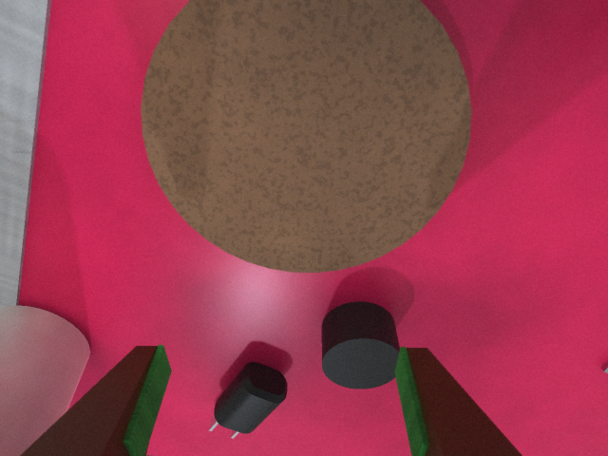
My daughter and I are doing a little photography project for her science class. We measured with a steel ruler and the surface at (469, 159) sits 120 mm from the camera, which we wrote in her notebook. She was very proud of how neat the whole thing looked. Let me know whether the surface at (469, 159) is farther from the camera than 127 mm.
No.
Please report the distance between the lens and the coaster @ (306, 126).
112 mm.
